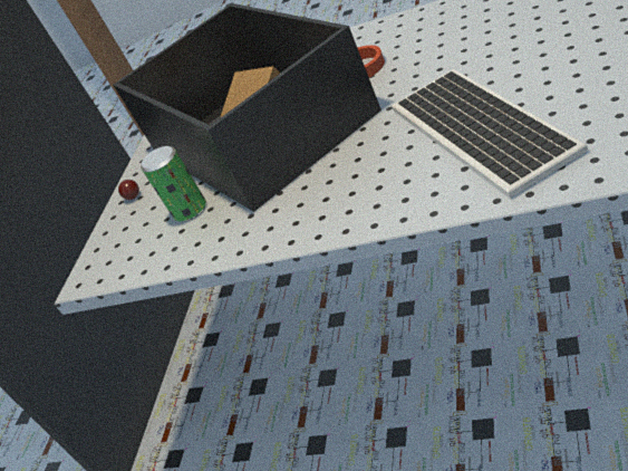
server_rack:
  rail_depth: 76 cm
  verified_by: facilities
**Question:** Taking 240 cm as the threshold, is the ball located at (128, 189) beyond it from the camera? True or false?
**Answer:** False

